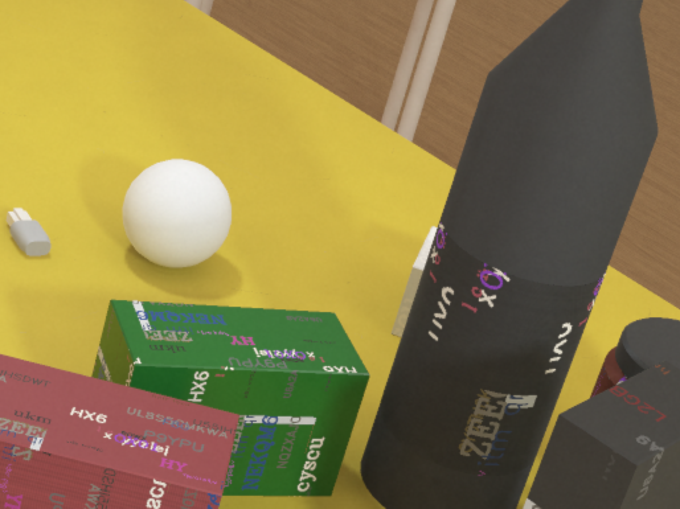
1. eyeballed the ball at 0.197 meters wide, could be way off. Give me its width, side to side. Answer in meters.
0.065
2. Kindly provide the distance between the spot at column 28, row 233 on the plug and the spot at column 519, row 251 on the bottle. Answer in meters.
0.346
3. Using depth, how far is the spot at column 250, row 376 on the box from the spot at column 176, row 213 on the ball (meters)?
0.21
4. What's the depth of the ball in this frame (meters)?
1.016
